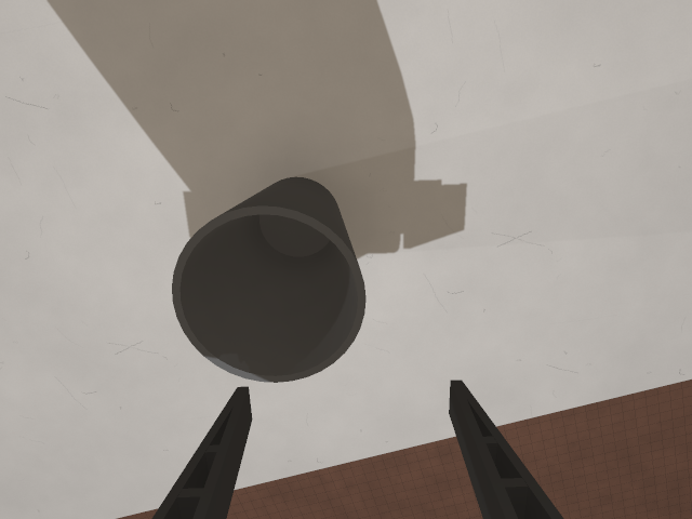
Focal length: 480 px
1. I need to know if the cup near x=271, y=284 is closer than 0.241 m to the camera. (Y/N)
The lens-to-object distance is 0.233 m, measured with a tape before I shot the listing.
Y
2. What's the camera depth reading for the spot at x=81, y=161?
approximately 0.252 m
